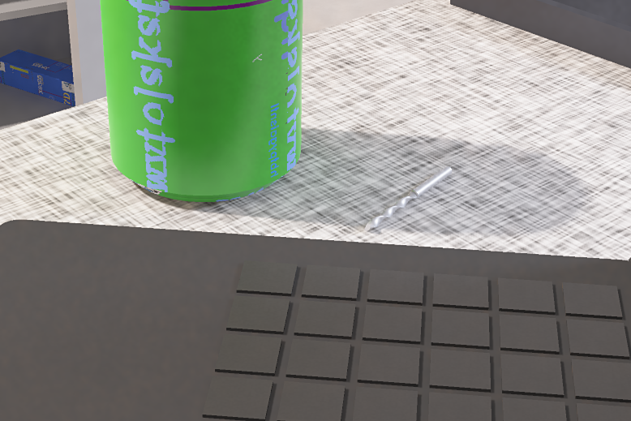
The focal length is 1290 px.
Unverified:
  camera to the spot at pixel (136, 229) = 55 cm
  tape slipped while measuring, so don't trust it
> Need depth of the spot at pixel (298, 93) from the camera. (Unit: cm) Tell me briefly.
The spot at pixel (298, 93) sits about 44.7 cm away.
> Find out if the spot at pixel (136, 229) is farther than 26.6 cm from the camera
yes
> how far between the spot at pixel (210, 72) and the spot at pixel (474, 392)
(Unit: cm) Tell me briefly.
Roughly 14.1 cm.
